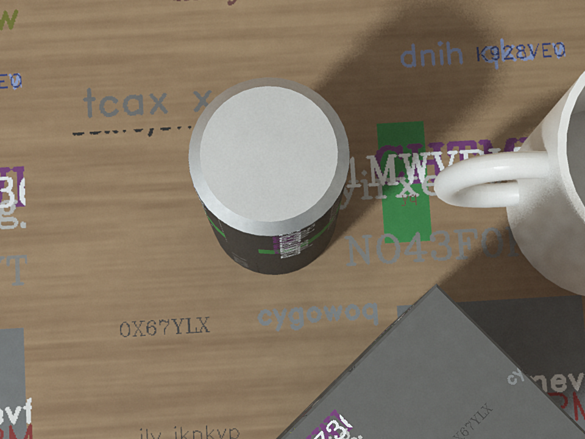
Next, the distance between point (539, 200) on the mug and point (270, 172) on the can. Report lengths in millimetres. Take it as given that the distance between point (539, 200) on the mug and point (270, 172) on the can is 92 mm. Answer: 92
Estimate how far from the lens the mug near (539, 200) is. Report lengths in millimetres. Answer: 388
